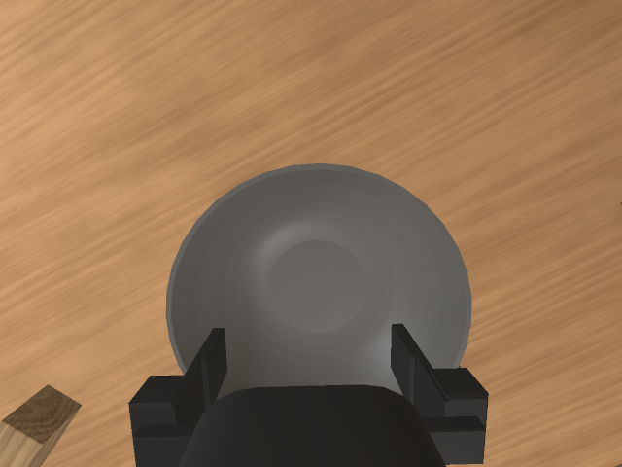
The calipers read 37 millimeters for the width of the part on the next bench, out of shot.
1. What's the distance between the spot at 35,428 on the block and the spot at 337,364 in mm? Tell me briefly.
Somewhere around 212 millimeters.
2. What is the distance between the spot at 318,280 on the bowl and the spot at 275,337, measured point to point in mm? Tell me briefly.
Around 52 millimeters, point to point.
